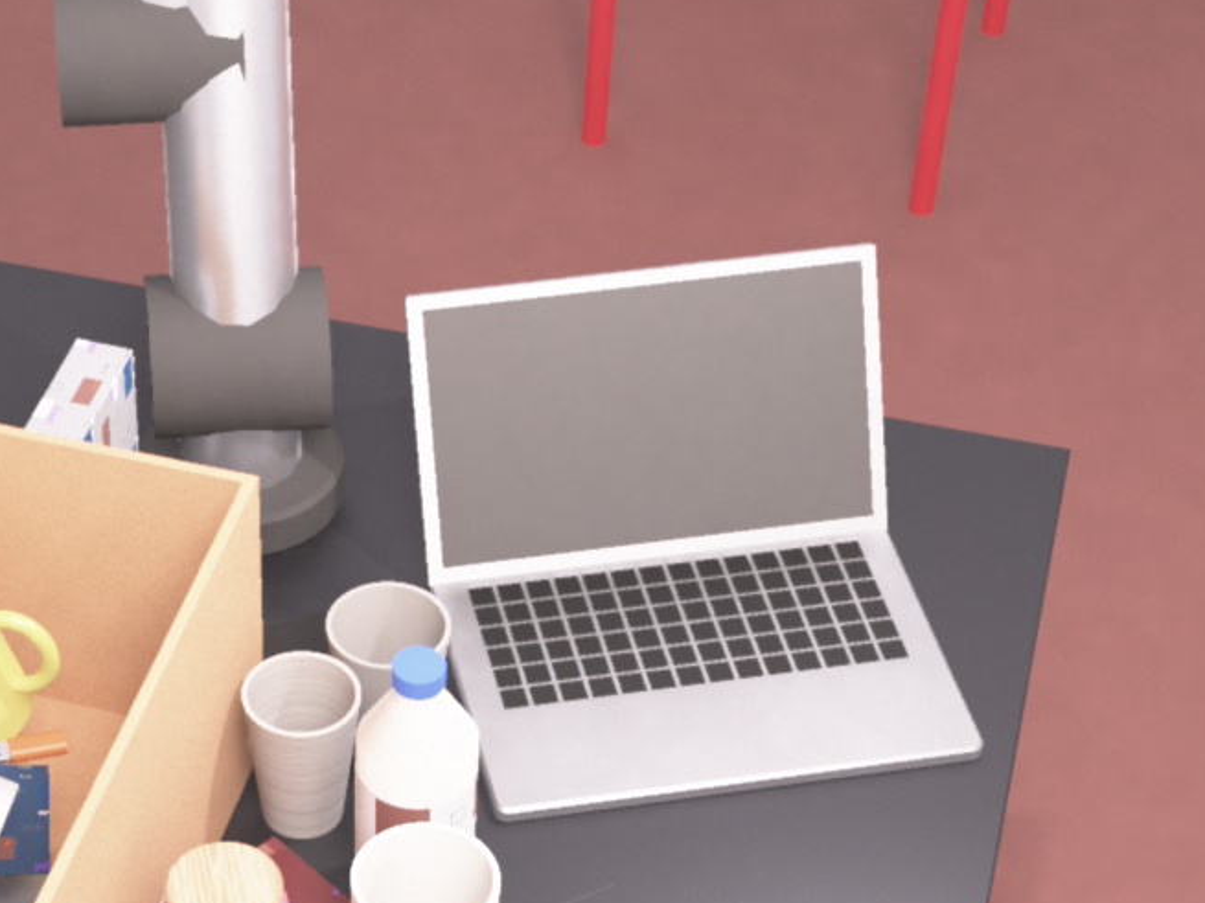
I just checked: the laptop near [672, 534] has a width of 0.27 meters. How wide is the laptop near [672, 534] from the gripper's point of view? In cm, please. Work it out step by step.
Physical size ≈ 27.0 cm (your figure)
There's nothing to calculate: the width is 27.0 cm.
